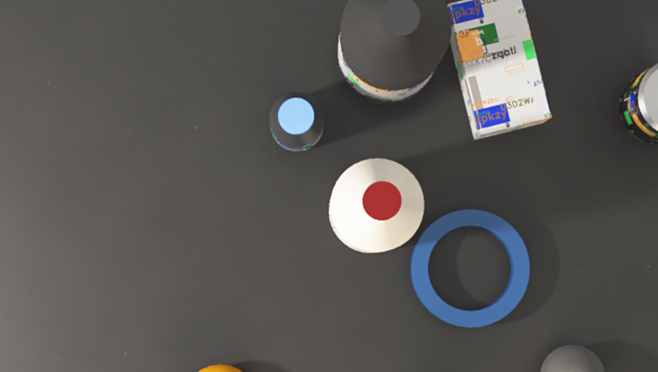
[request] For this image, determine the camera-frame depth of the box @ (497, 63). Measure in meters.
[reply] 1.87 m
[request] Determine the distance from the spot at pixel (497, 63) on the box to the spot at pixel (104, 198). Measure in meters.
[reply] 0.37 m
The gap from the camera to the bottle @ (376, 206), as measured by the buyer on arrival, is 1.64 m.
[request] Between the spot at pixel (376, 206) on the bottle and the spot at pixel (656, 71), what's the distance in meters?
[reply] 0.32 m
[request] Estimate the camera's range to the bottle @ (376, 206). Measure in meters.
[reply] 1.64 m
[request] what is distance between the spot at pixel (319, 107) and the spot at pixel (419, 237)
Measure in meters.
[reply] 0.17 m
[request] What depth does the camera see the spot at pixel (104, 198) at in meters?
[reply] 1.94 m
